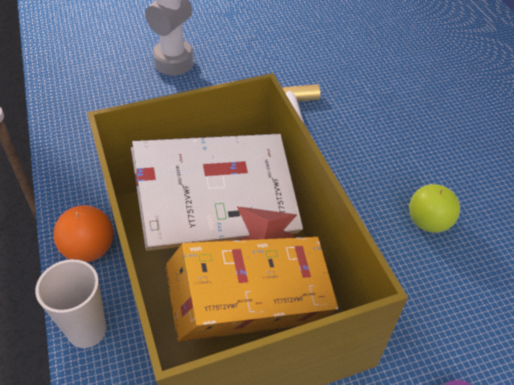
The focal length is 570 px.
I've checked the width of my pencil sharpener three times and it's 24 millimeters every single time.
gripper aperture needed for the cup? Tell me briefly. Roughly 62 millimeters.
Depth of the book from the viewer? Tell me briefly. 713 millimeters or so.
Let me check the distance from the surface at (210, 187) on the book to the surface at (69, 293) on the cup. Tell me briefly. Around 216 millimeters.
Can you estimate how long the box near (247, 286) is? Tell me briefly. close to 182 millimeters
